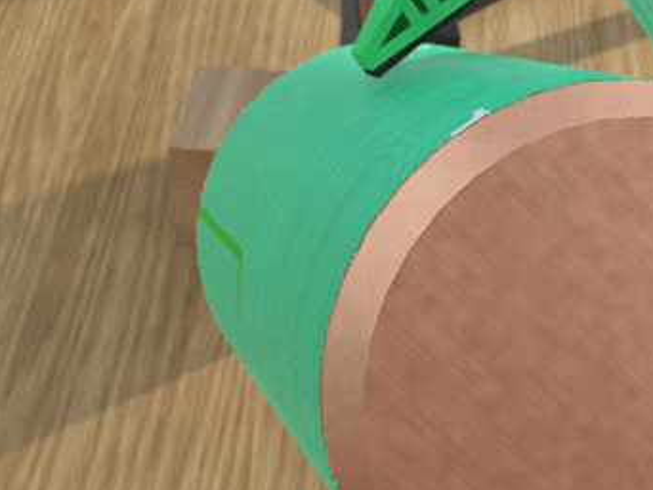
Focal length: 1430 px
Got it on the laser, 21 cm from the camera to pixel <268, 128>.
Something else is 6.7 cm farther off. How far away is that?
27.7 cm.
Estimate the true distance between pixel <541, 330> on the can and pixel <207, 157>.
Around 21.7 cm.
